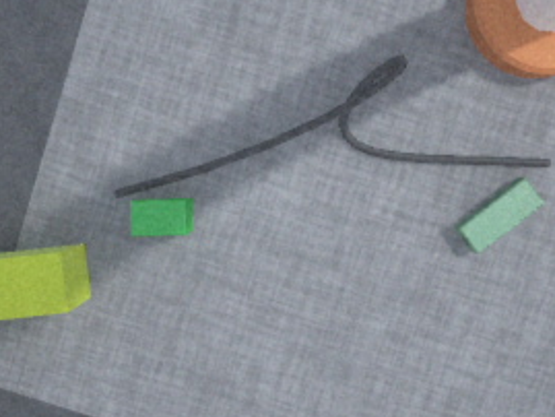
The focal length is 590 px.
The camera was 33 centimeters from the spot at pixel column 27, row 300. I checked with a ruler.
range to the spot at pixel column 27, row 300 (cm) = 33
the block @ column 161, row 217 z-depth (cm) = 34.1
